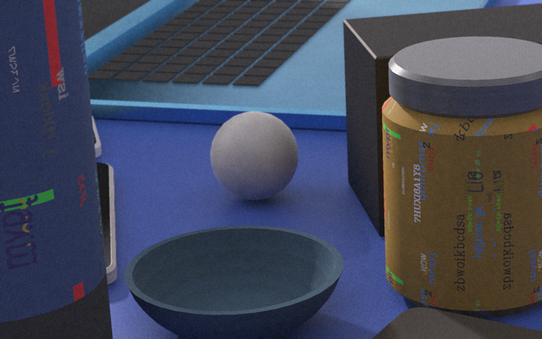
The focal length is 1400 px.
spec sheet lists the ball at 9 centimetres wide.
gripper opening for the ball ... 9 centimetres
